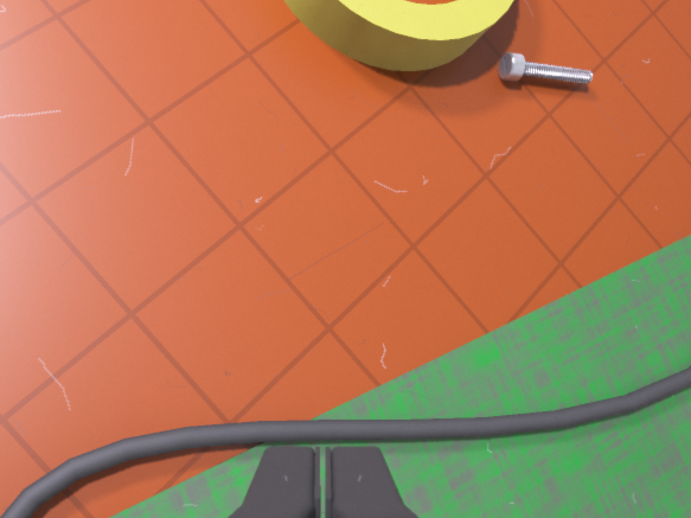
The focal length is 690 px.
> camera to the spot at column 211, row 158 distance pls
23.8 cm.
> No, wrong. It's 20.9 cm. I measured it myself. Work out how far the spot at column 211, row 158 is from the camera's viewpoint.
20.9 cm.
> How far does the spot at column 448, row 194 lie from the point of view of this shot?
23.8 cm.
